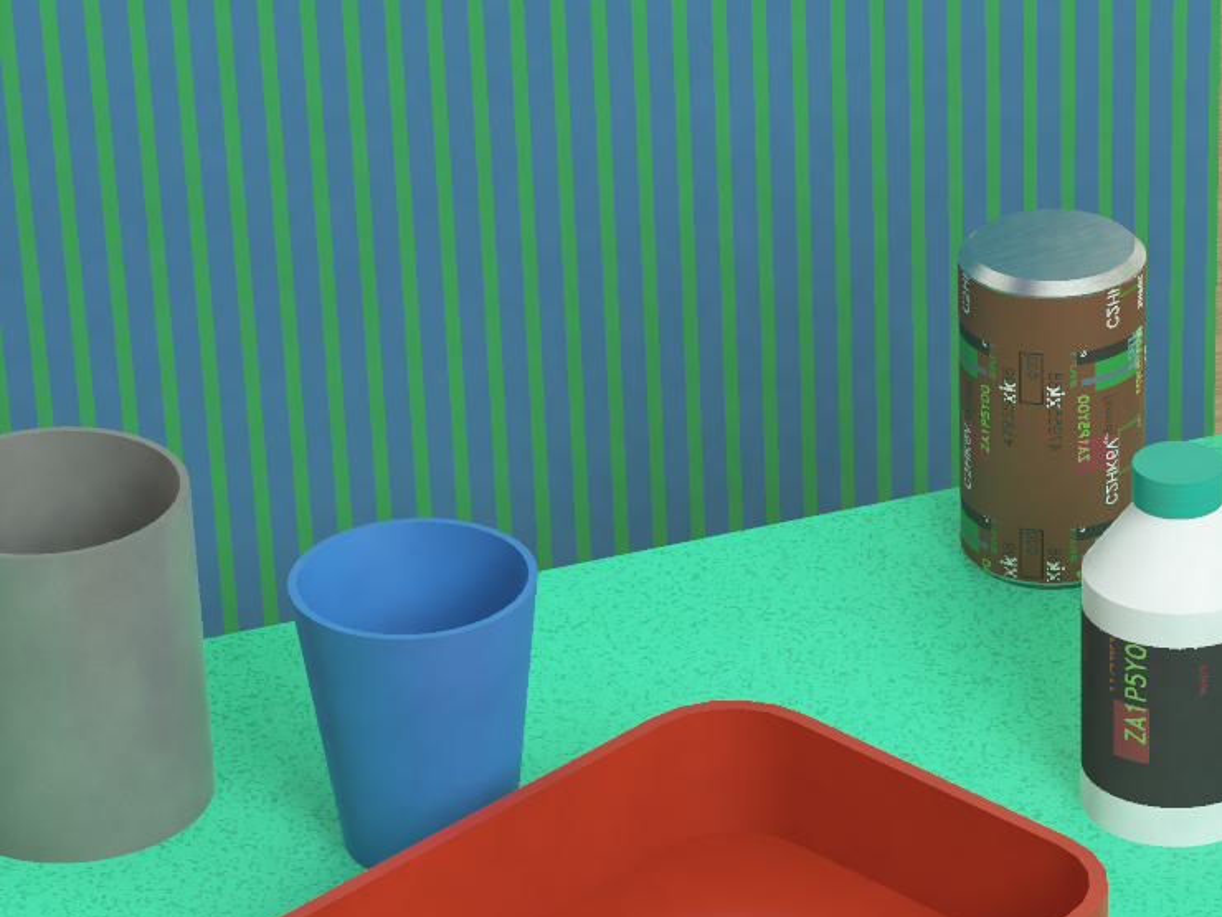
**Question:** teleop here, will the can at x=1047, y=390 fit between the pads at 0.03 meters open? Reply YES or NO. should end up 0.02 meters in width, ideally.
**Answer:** NO.

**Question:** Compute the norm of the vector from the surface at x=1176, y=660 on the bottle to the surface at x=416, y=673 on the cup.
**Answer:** 0.24 meters.

